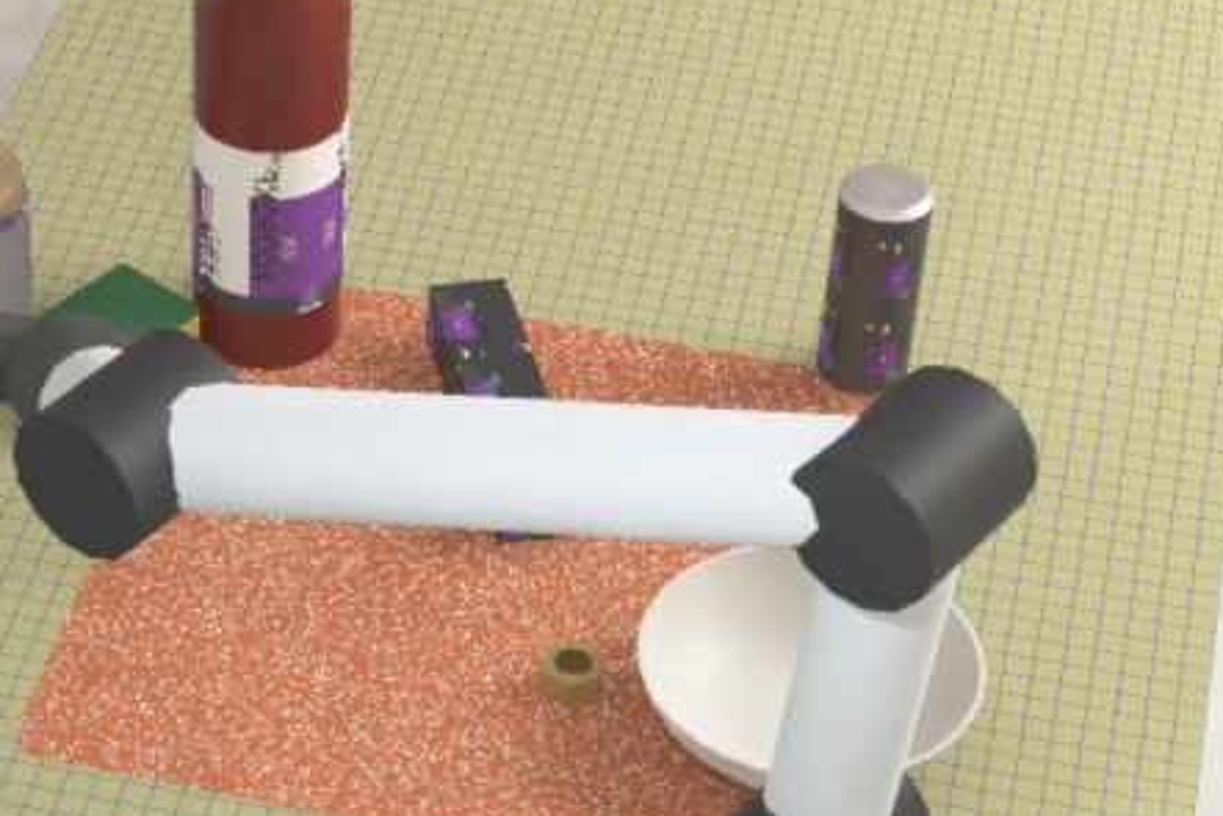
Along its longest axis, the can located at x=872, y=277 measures 0.14 meters.
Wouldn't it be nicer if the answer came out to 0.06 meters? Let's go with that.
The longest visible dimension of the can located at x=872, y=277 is 0.14 meters.
